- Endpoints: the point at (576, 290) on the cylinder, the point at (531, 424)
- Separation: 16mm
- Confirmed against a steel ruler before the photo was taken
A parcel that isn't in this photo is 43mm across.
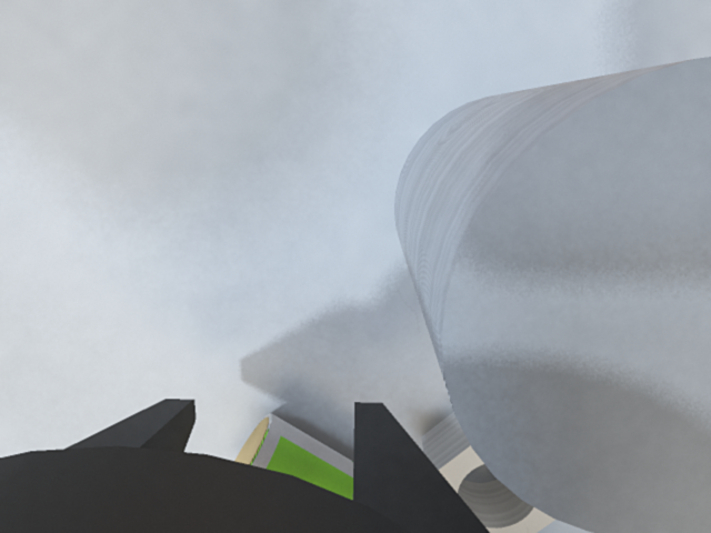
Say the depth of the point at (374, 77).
119mm
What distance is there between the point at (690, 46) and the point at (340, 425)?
131mm
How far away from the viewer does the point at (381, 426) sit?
103mm
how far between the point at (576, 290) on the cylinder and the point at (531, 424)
16mm
